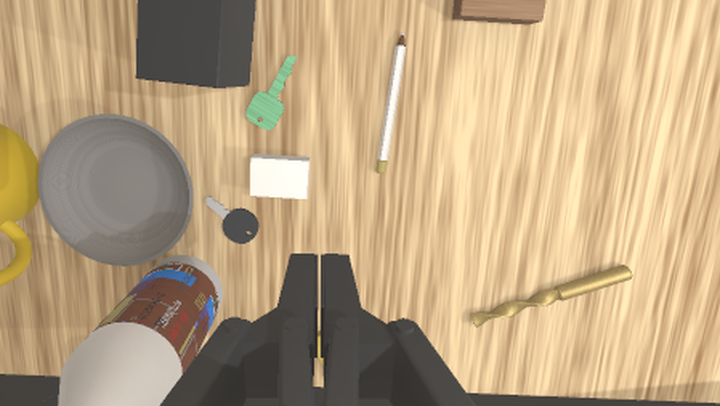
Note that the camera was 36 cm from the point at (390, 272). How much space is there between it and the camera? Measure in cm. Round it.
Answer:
36 cm
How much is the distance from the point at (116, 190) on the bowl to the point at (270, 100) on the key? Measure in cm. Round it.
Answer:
14 cm
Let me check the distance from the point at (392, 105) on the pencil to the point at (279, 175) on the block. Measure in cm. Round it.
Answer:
9 cm
